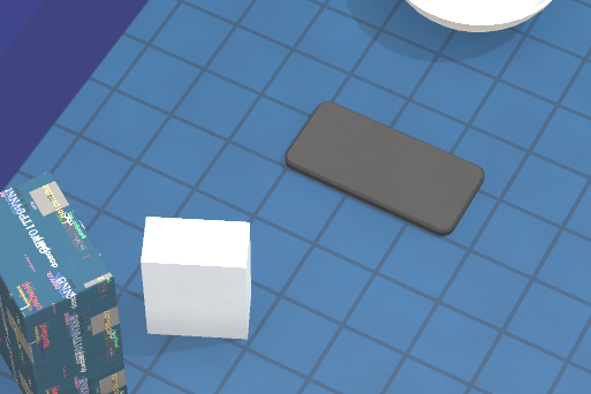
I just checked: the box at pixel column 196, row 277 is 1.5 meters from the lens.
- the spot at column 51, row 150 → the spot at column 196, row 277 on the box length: 0.2 meters
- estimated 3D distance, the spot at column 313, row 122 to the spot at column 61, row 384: 0.3 meters
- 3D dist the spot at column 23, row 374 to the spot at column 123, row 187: 0.2 meters
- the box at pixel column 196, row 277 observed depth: 1.5 meters
